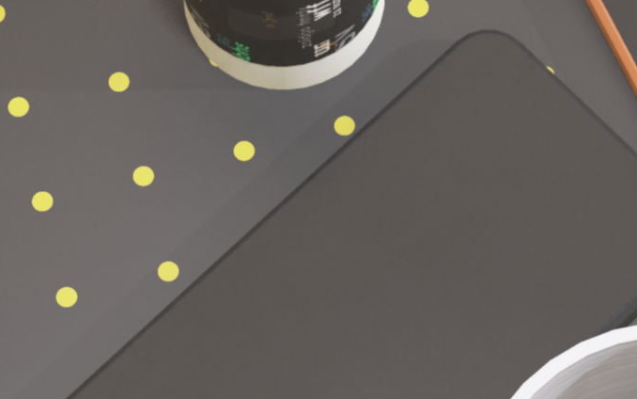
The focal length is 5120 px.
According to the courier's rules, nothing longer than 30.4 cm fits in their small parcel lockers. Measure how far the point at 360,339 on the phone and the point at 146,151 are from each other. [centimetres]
about 7 centimeters
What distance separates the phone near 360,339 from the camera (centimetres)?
about 115.4 centimeters
